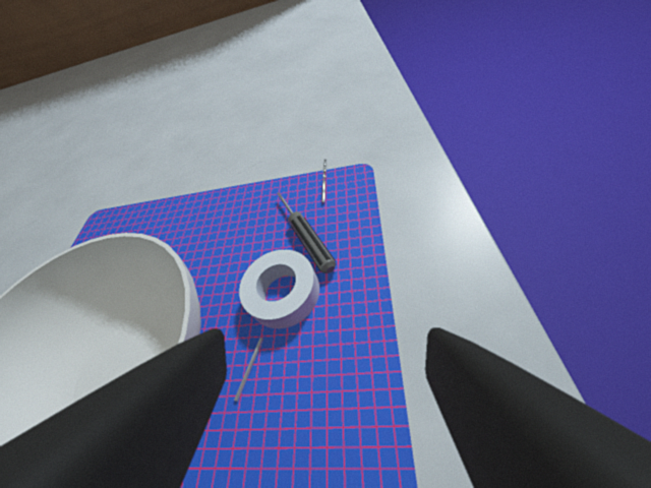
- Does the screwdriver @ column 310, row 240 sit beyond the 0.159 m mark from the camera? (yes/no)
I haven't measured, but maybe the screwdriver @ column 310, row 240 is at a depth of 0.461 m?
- Yes.
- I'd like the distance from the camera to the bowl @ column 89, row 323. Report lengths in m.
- 0.26 m.
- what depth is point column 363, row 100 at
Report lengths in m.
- 0.383 m.
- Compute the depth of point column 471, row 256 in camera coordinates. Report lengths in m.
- 0.229 m.
